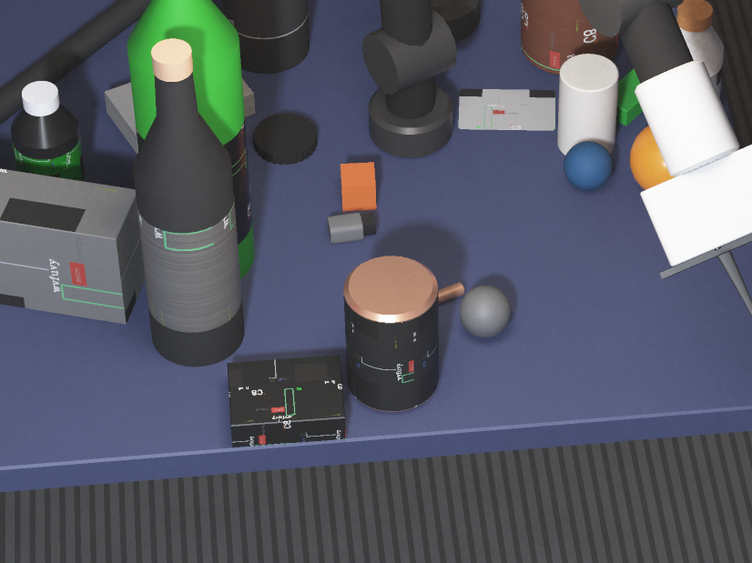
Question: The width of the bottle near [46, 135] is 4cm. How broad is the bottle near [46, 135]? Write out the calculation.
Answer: True size = 4.0 cm (as stated)
No estimate is needed, so the answer is 4.0 cm.
